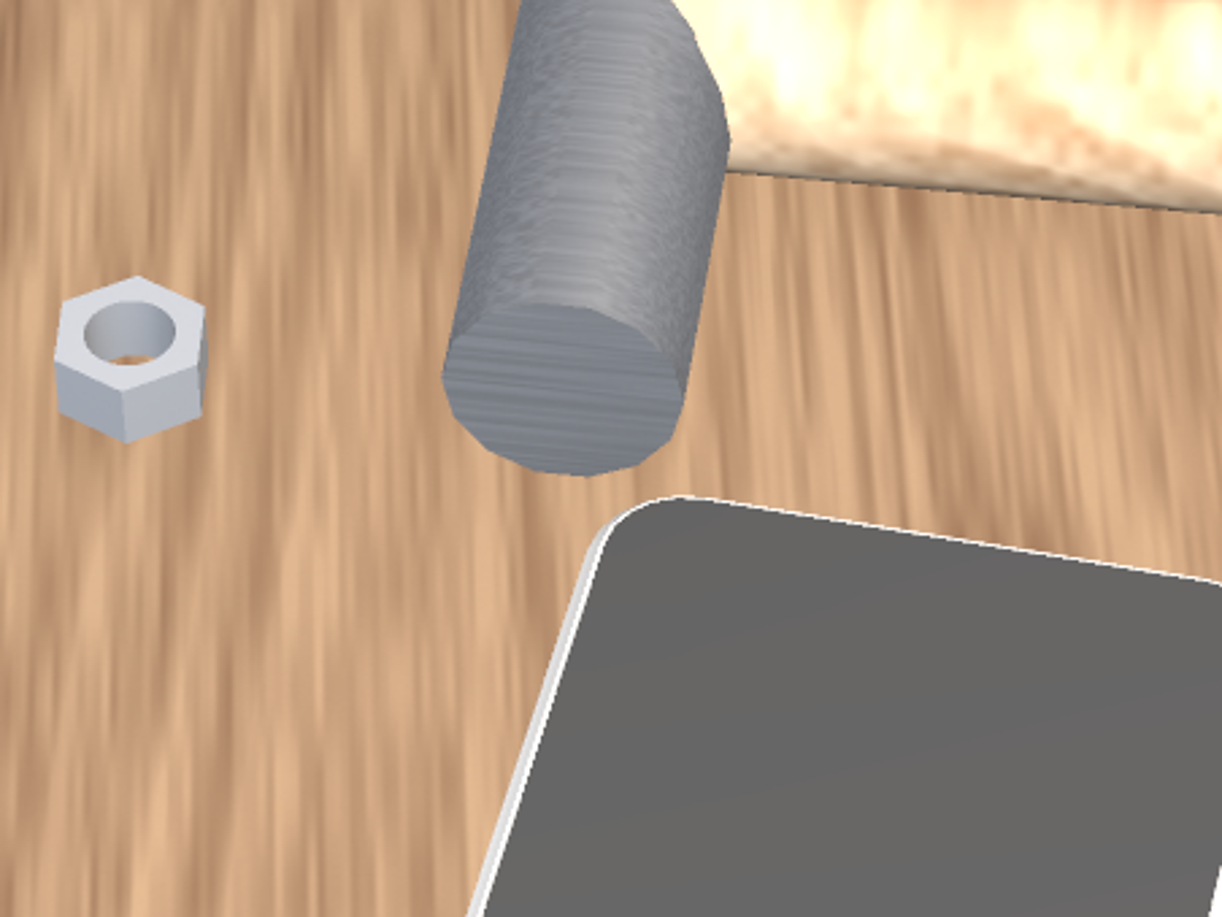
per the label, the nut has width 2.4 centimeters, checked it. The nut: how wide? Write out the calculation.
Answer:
Actual size = 2.4 cm (given)
There's nothing to calculate: the width is 2.4 cm.
